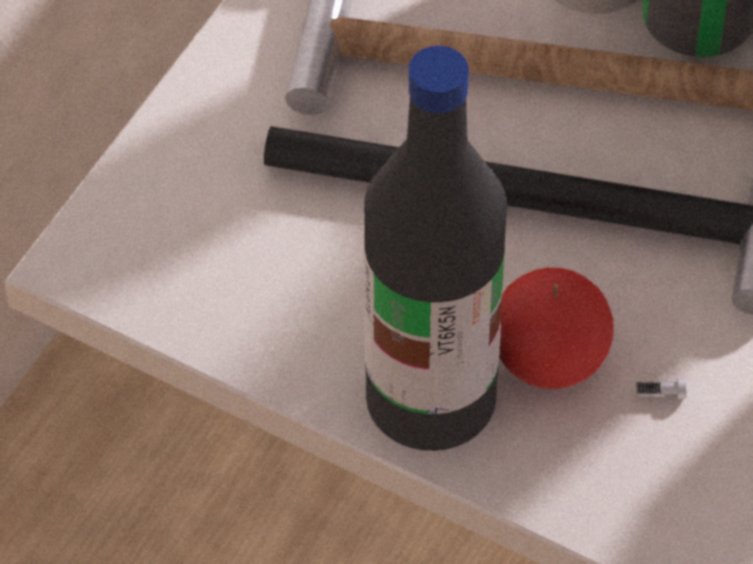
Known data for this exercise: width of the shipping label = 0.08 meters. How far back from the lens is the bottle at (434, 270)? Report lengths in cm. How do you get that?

Actual size ≈ 7.4 cm
Edges: (364, 248), (504, 248)
Size in the image = 504 - 364 = 140 px
Focal length ≈ 3040 px
Distance from the camera = focal length · actual size / size in the image = 3040 · 7.4 / 140 = 160.7 cm
